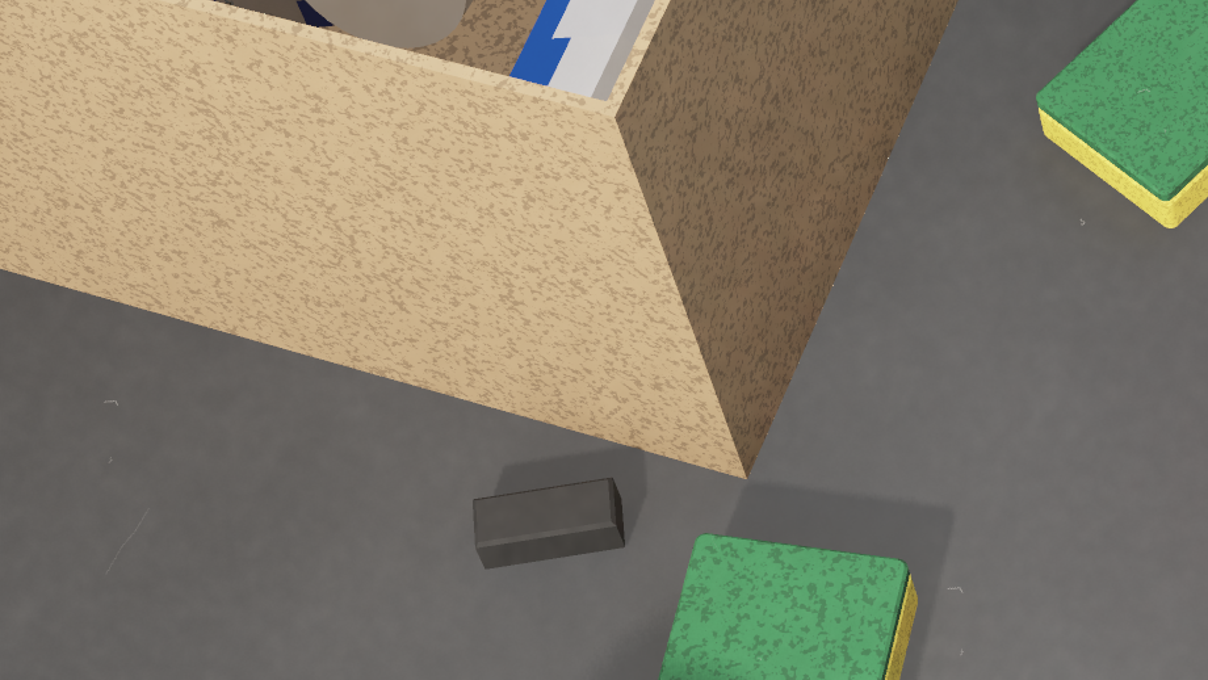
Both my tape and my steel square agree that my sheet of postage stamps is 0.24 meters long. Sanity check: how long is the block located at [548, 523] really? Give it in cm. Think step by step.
Depth ≈ 150.3 cm
Edge pixels: (475, 535), (621, 511)
Apparent size = √((621 − 475)² + (535 − 511)²) = 148 px
Focal length ≈ 4680 px
True size = depth × apparent size ÷ focal length = 150.3 × 148 ÷ 4680 = 4.8 cm
